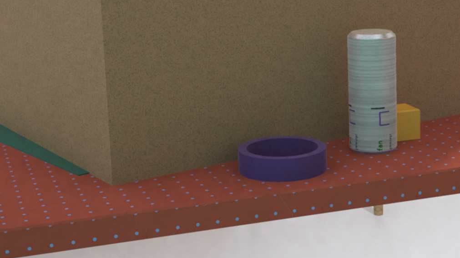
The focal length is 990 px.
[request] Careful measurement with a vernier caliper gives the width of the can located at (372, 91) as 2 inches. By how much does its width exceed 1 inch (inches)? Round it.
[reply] 1 inch.
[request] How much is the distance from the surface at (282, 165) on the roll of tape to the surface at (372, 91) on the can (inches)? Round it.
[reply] 6 inches.
